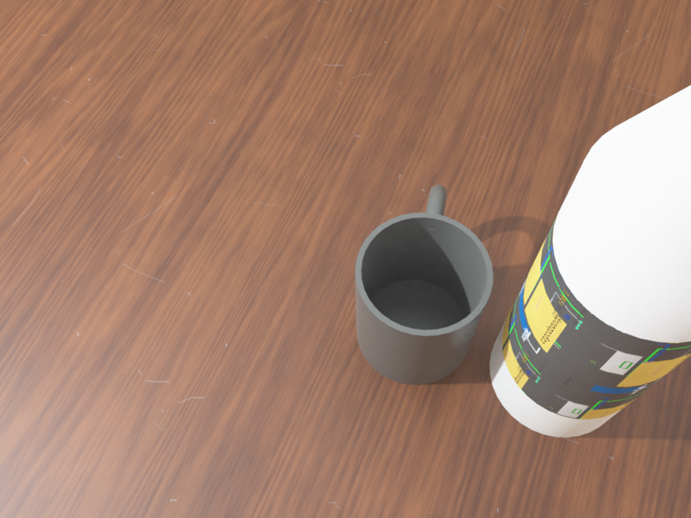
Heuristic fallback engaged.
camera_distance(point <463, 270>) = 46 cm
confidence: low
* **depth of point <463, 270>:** 38.1 cm
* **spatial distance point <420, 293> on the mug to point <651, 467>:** 15.9 cm
